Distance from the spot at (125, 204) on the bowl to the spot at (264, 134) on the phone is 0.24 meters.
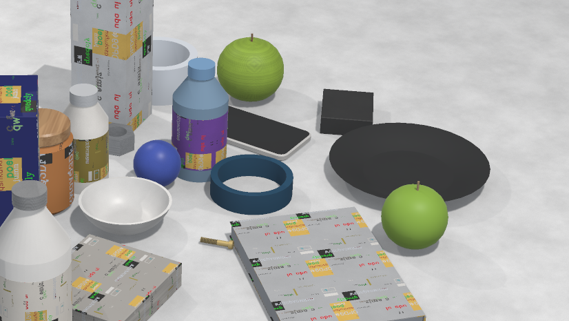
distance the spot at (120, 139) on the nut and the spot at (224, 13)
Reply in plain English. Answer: It comes to 0.46 meters.
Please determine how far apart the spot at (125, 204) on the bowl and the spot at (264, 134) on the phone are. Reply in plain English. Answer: 0.24 meters, as you mentioned.
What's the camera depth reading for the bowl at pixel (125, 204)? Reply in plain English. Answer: 1.74 meters.
